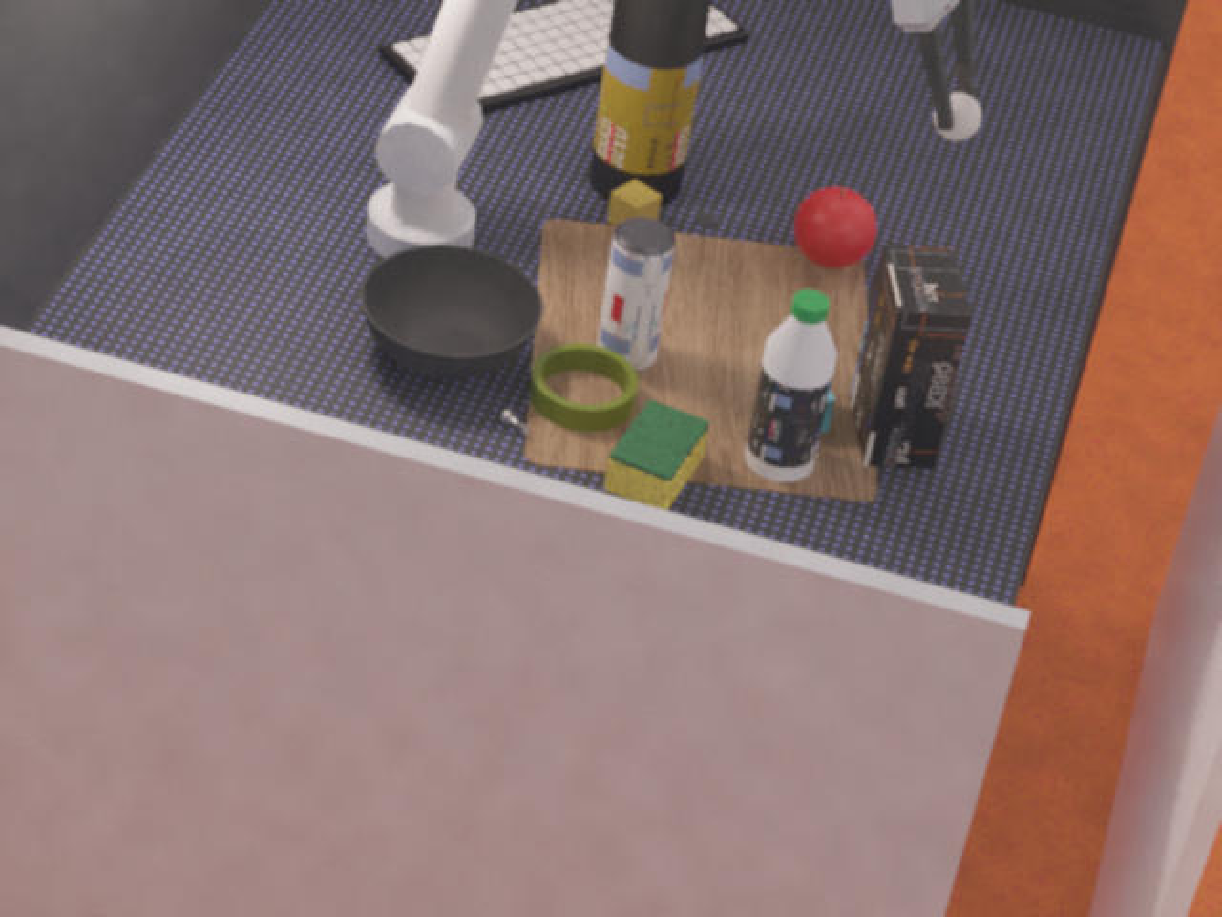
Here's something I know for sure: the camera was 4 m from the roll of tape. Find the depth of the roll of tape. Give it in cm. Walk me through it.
Distance from the camera = 400.0 cm (your figure)
Answer: 400.0 cm
